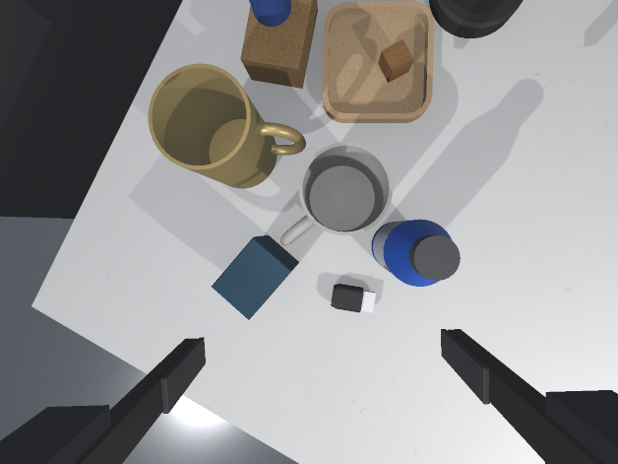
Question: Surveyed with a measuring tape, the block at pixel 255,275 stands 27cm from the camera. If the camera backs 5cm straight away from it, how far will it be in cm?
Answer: 32cm.

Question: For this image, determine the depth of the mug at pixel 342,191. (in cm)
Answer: 32.7cm.

